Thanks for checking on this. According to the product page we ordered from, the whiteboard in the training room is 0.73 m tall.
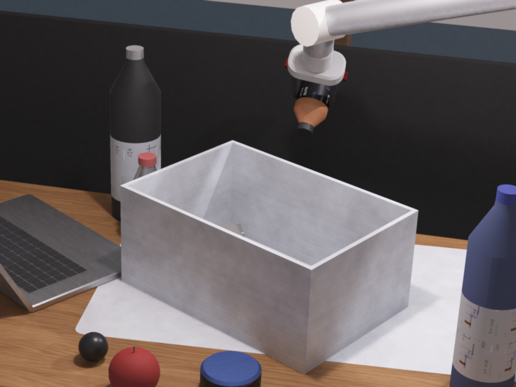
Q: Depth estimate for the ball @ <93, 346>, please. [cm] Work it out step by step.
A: Actual size ≈ 4.2 cm
Endpoints: (82, 336), (103, 357)
Apparent size = √((103 − 82)² + (357 − 336)²) = 30 px
Focal length ≈ 1180 px
Distance from the camera = focal length × actual size / apparent size = 1180 × 4.2 / 30 = 165.2 cm
